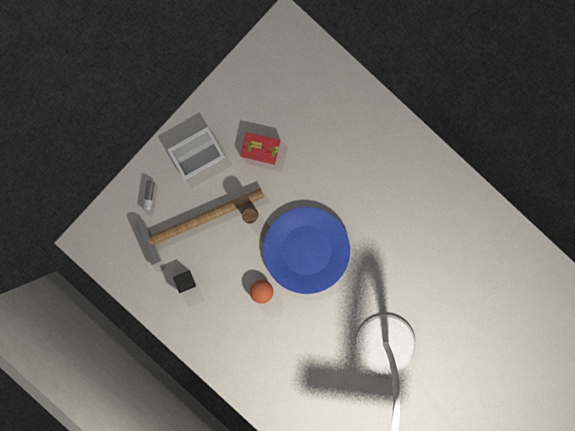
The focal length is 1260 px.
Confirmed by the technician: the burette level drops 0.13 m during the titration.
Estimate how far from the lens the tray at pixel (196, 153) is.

It's about 3.05 m away.

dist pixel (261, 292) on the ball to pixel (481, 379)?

0.58 m

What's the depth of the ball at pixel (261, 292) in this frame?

3.01 m from the camera.

